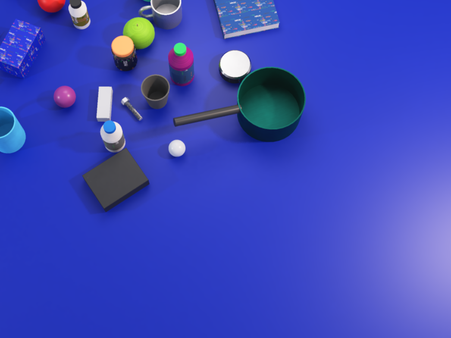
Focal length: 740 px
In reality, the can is 0.08 m wide.
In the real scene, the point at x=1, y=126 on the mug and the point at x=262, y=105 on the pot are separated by 0.68 m, point to point.
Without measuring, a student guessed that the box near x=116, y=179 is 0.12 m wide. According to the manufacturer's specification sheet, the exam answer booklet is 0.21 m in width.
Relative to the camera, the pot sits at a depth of 1.92 m.
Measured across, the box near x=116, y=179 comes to 0.13 m.
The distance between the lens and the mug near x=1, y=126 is 1.92 m.
